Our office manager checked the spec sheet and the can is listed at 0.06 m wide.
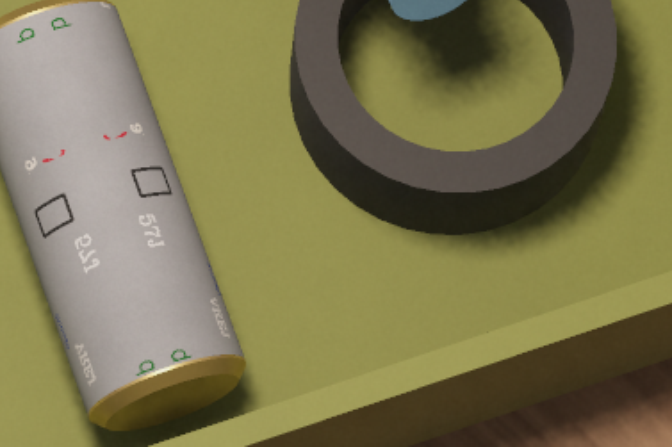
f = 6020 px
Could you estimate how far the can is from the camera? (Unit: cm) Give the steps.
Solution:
Actual size: about 6.0 cm (from the question)
Edges: (25, 239), (179, 183)
Size in pixels = sqrt((179 - 25)^2 + (239 - 183)^2) = 164 px
Depth = focal length * actual size / size in pixels = 6020 * 6.0 / 164 = 220.2 cm
